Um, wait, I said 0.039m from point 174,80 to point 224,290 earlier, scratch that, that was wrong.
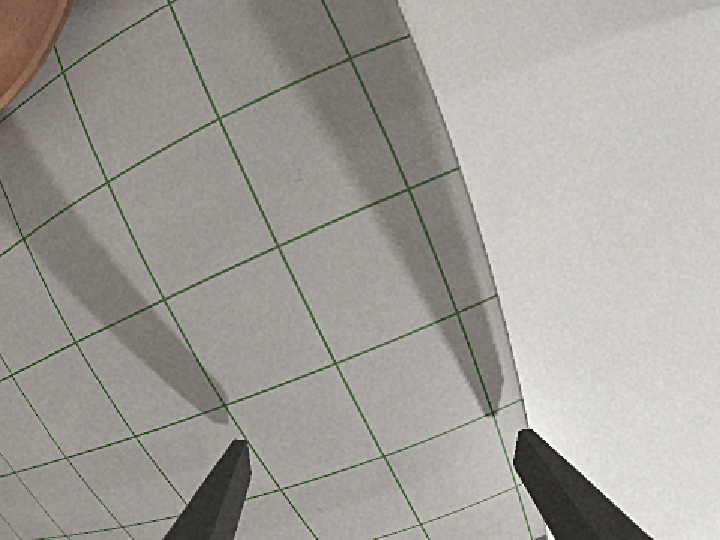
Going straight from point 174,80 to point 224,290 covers 0.069m.
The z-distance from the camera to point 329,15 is 0.12m.
